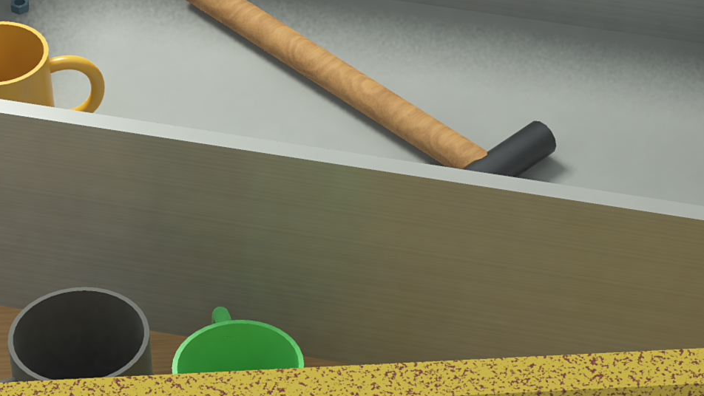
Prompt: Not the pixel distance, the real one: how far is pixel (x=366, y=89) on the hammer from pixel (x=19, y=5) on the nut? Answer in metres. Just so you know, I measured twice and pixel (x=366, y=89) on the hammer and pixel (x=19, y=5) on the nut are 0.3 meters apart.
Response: 0.3

